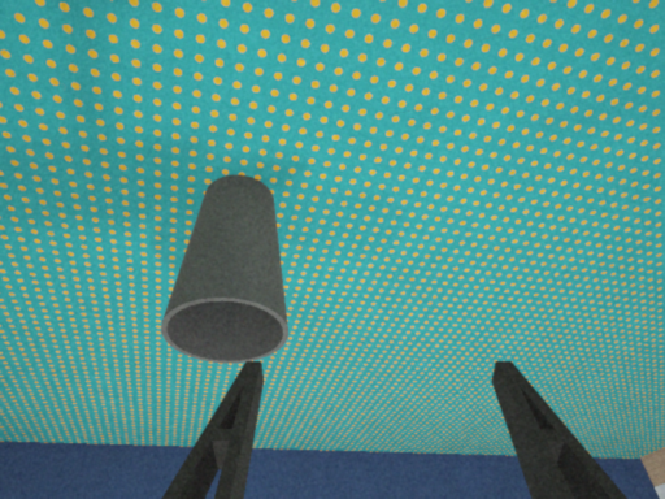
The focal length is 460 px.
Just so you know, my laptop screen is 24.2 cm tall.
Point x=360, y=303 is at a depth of 42.8 cm.
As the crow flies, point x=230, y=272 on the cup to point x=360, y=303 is 20.7 cm.
